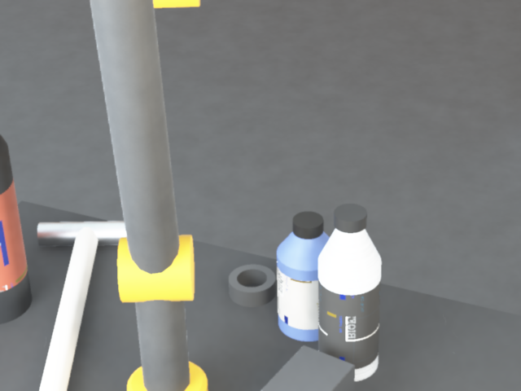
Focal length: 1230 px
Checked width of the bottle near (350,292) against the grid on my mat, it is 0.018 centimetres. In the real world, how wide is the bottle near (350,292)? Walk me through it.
0.018 centimetres can't be right, so I'll go by the picture.
Depth ≈ 114.4 cm
Edge pixels: (318, 292), (379, 292)
Size in pixels = 379 - 318 = 61 px
True size = depth * size in pixels / focal length = 114.4 * 61 / 1230 = 5.7 cm
